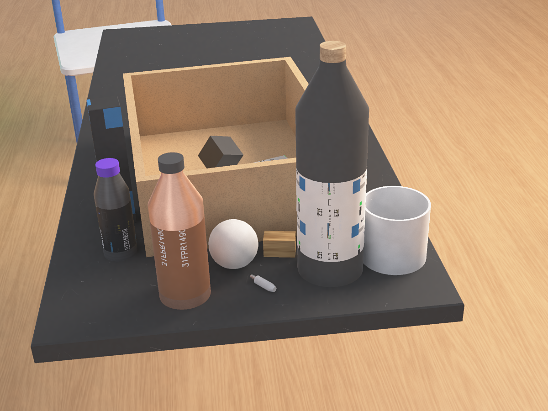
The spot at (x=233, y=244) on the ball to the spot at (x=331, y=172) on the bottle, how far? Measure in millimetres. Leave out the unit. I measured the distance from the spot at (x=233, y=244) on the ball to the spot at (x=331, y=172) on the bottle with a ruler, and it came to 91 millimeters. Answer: 91
